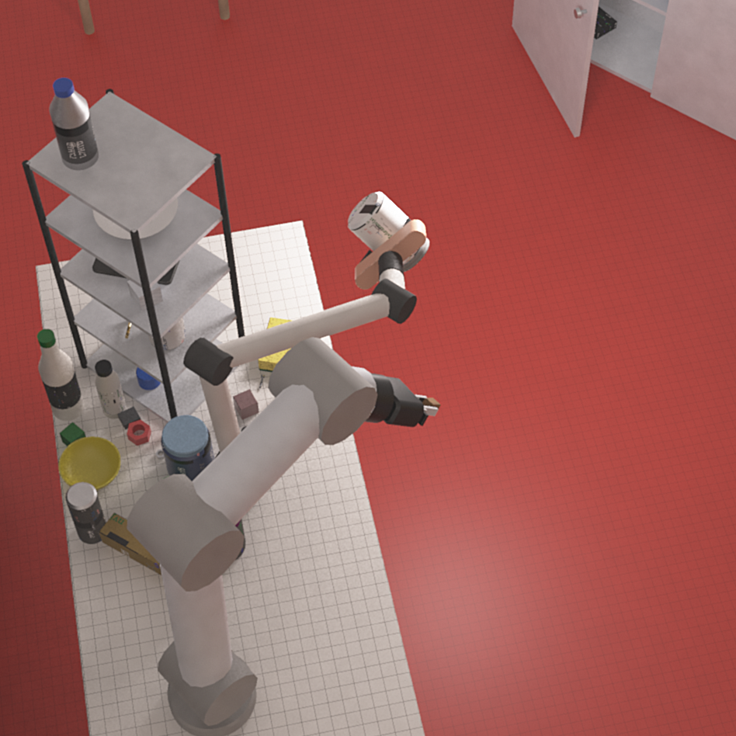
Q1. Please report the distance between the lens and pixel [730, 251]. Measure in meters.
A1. 3.98

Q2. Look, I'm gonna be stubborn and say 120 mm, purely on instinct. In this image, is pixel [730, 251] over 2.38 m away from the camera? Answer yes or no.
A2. yes

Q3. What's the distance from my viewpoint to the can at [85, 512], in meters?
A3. 2.68

